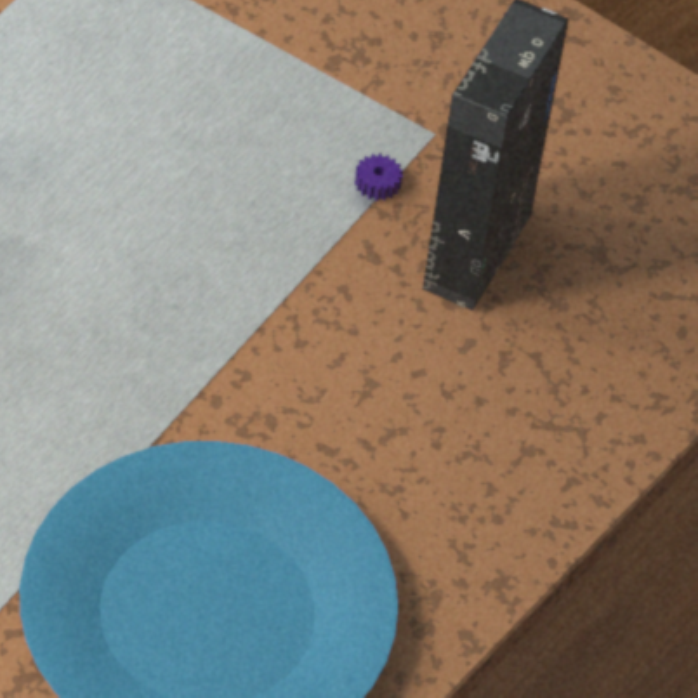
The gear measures 0.03 m across.
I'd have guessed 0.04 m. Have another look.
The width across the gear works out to 0.03 m.
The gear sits 1.9 m from the camera.
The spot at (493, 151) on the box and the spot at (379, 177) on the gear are 0.17 m apart.
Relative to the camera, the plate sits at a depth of 1.72 m.
